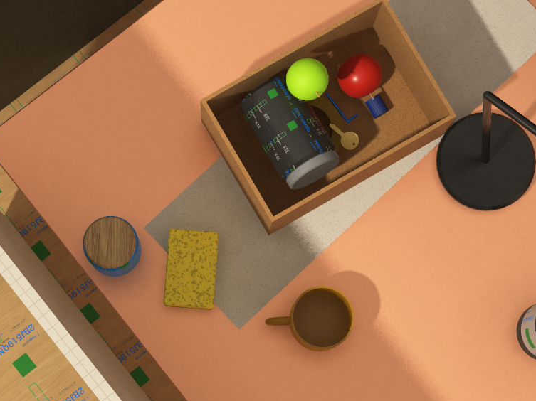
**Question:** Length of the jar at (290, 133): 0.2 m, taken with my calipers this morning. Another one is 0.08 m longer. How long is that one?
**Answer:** That comes to 0.28 m.

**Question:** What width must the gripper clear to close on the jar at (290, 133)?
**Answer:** 0.11 m wide.

